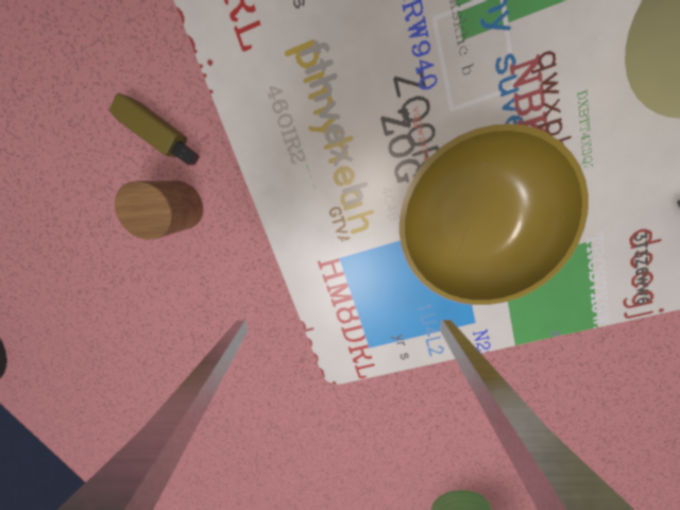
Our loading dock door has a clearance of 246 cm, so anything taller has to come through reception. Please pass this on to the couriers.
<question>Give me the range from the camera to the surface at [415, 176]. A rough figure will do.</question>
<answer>13 cm</answer>
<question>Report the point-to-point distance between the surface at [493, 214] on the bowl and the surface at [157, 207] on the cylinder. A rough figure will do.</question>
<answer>19 cm</answer>
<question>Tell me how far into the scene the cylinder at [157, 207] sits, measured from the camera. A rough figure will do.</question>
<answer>14 cm</answer>
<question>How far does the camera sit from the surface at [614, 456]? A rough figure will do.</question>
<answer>21 cm</answer>
